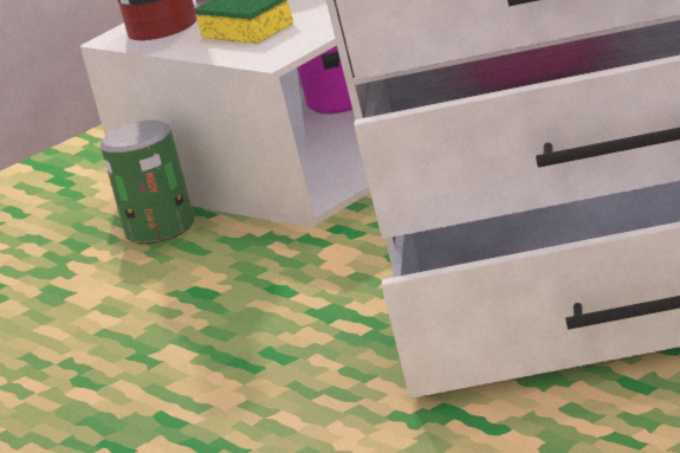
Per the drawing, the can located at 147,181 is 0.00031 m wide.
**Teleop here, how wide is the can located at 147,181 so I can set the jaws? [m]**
Roughly 0.07 m. The 0.00031 m figure must have the wrong number or unit.

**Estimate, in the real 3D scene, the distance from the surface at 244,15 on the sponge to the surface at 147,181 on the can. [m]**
Approx. 0.19 m.

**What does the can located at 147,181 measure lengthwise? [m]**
Approx. 0.12 m.

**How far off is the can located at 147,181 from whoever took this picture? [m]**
Approx. 3.37 m.

